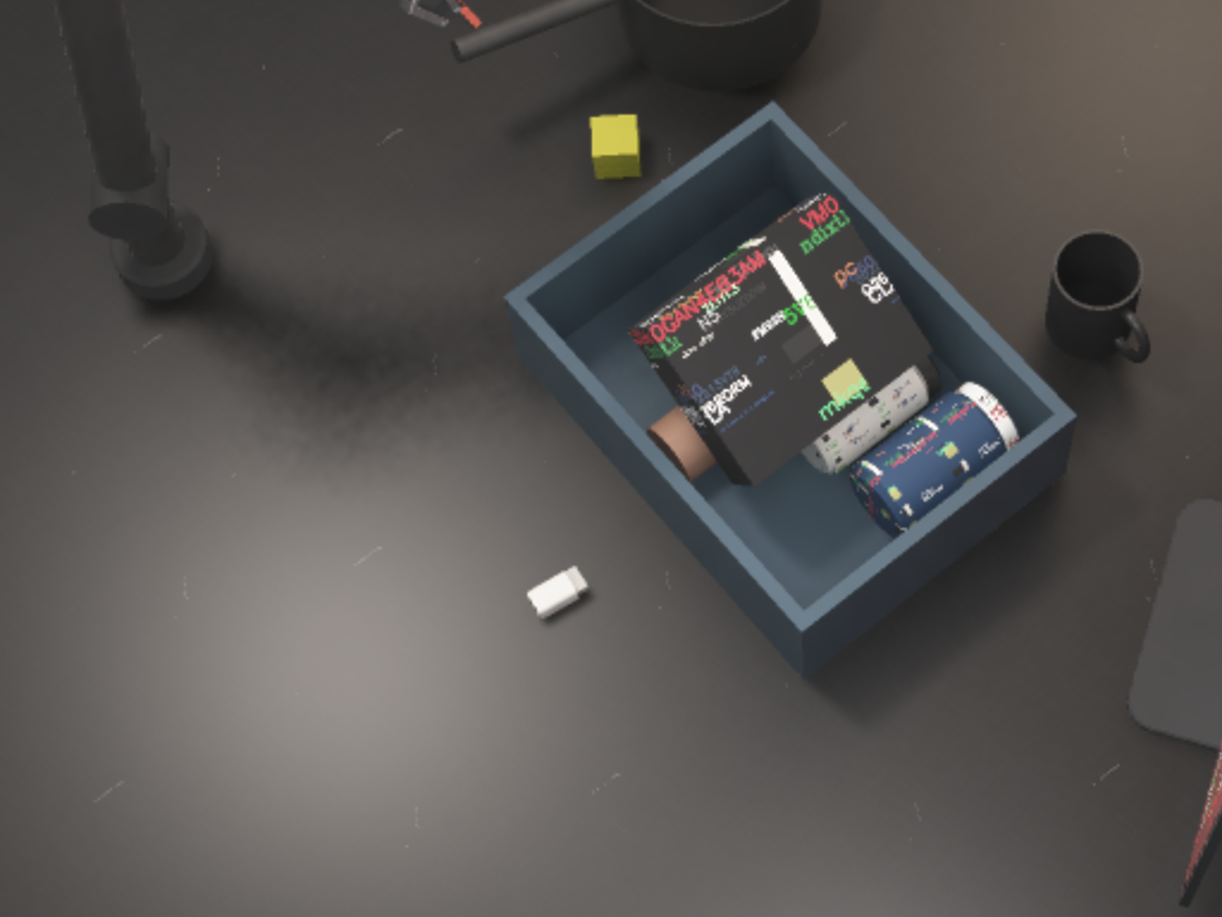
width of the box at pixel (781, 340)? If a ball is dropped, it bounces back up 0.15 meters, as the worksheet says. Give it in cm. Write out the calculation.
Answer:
Distance ~ 224.4 cm
Opposite edges: (685, 411), (880, 269)
Span in the image = sqrt((880 - 685)**2 + (411 - 269)**2) = 241 px
Focal length ~ 2680 px
Real span = distance * span in the image / focal length = 224.4 * 241 / 2680 = 20.2 cm
